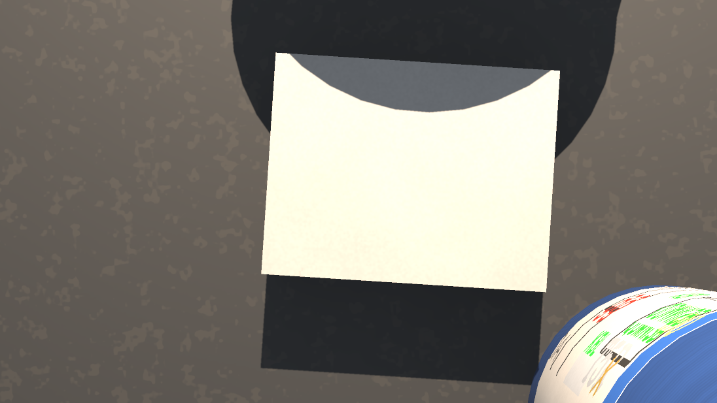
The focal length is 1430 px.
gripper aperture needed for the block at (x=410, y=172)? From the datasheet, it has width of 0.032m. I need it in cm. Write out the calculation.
Physical size = 3.2 cm (given)
So the width is 3.2 cm.
